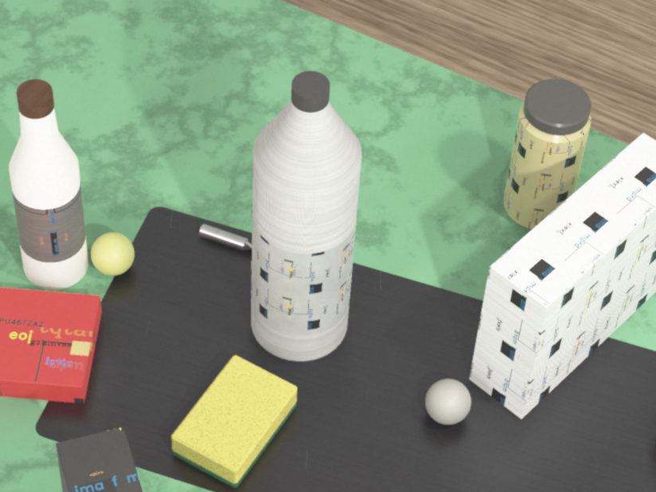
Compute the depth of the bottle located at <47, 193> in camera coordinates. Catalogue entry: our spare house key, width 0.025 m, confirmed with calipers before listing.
roughly 1.5 m

